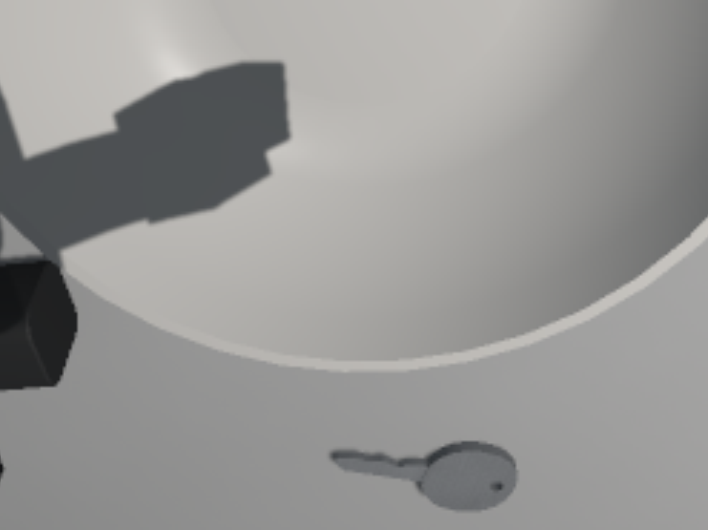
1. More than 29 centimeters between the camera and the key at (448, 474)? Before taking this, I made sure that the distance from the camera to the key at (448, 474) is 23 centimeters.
no
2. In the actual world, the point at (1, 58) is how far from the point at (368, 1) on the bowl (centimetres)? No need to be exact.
approx. 6 centimeters
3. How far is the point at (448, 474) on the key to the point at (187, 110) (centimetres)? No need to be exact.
approx. 11 centimeters
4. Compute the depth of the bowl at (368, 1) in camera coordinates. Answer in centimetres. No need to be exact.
approx. 15 centimeters
